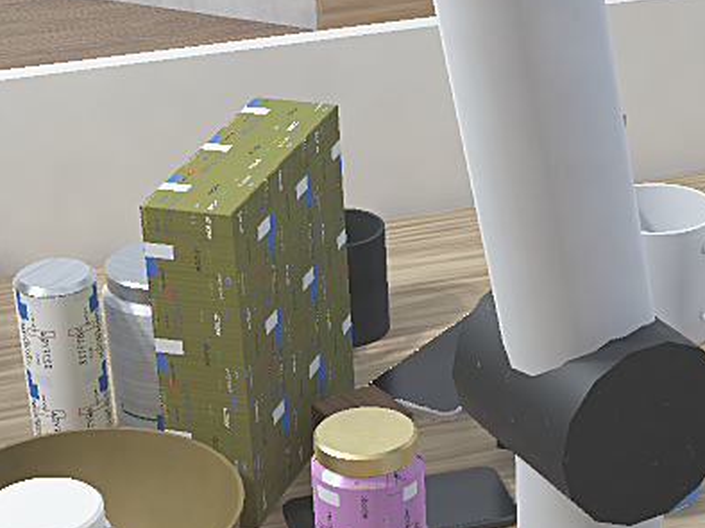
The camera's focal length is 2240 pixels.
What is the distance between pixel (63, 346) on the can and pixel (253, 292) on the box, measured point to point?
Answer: 0.16 m
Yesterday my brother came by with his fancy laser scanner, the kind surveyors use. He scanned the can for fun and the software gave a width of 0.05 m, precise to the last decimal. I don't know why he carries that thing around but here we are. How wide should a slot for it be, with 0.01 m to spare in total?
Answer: 0.06 m
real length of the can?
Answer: 0.11 m
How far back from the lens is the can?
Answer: 1.38 m
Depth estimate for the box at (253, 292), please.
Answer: 1.31 m
